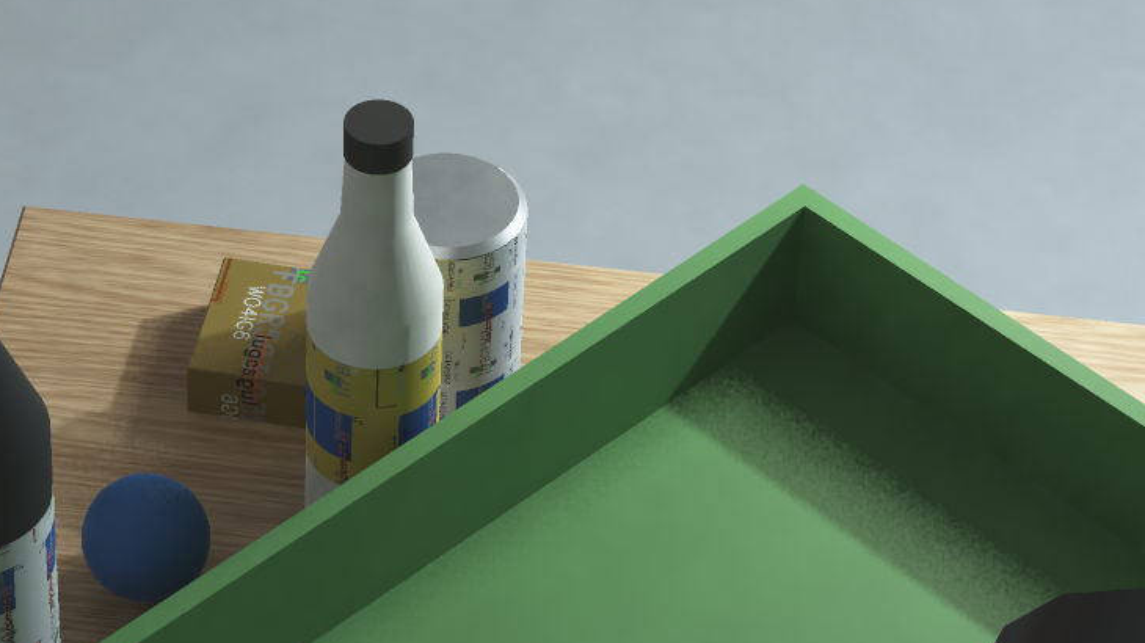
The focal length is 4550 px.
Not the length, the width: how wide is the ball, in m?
0.06 metres.
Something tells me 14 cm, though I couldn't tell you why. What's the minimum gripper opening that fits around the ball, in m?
0.06 metres.
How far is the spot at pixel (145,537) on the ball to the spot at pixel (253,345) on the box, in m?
0.16 metres.
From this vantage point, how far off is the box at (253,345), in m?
2.13 metres.
